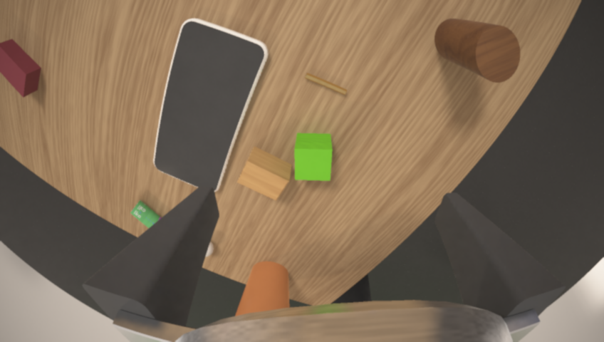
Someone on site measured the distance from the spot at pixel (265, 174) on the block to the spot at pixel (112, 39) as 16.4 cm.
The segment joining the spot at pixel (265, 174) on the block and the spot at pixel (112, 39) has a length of 16.4 cm.
